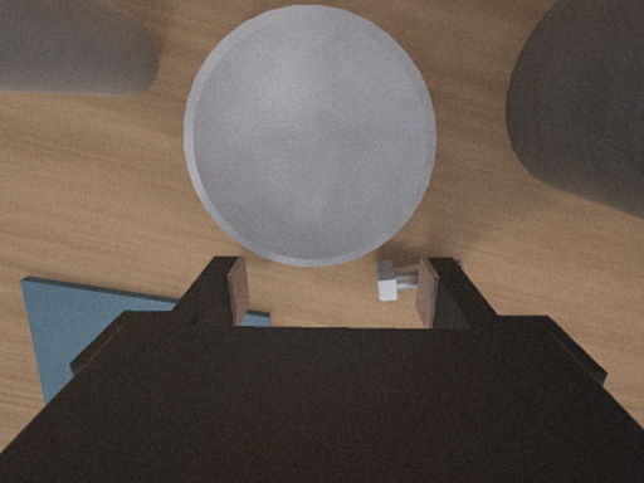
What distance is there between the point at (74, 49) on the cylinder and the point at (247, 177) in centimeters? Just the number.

5.8

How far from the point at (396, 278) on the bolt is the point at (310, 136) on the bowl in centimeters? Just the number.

6.2

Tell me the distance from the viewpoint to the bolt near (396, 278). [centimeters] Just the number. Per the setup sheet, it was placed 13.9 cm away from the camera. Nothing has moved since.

13.9

